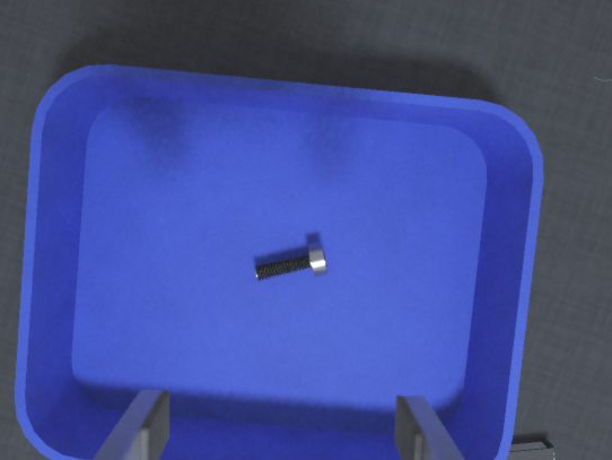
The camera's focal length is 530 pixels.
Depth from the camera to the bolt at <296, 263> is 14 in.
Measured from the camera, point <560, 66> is 15 in away.
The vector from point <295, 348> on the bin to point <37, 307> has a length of 7 in.
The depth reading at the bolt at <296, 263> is 14 in.
